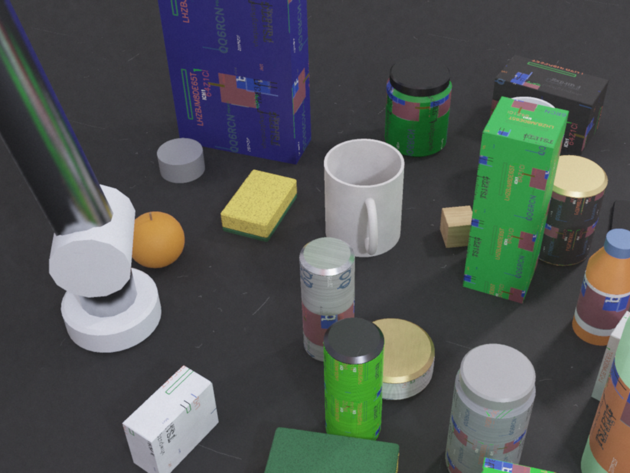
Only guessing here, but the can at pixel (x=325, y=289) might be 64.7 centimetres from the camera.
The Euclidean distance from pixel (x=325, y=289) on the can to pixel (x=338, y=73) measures 58.3 centimetres.
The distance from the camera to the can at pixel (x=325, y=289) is 81.2 centimetres.
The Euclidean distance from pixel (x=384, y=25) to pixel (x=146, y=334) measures 74.4 centimetres.
